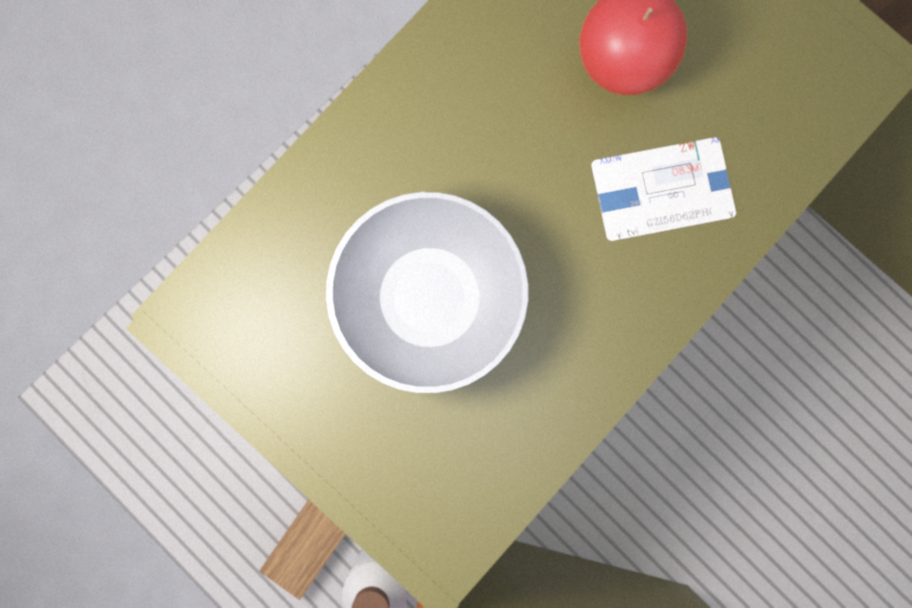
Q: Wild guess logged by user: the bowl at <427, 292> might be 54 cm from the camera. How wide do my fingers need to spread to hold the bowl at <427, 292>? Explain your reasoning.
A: Depth: about 41.9 cm
Edges: (327, 292), (526, 292)
Size in the image = 526 - 327 = 199 px
Focal length: about 710 px
Actual size = depth * size in the image / focal length = 41.9 * 199 / 710 = 11.7 cm
